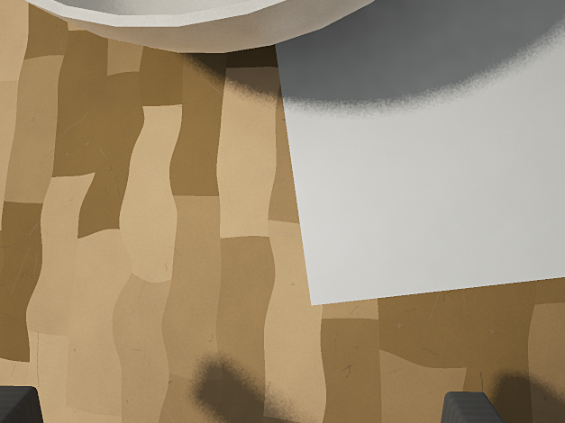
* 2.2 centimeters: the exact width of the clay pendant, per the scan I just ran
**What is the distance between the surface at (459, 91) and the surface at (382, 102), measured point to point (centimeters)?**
2.7 centimeters

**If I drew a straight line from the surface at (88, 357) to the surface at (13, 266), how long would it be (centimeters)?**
5.6 centimeters

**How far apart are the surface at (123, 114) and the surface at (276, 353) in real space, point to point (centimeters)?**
12.1 centimeters

